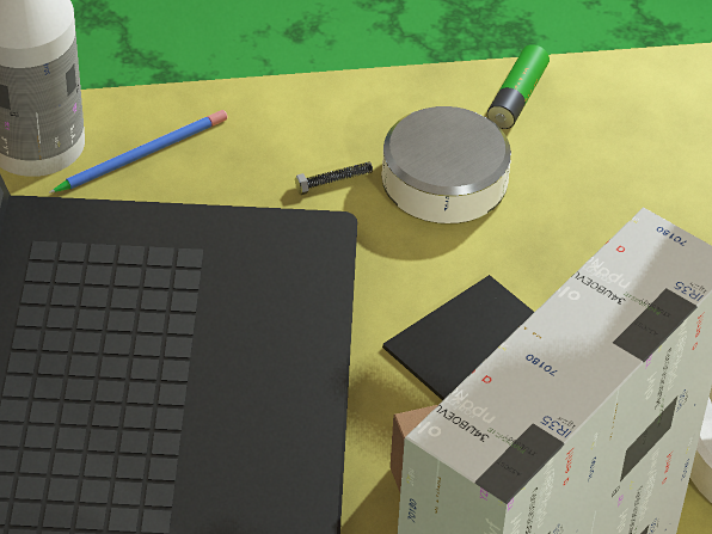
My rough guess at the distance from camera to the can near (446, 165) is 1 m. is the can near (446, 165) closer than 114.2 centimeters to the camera Nope.
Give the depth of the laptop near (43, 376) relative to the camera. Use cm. 130.1
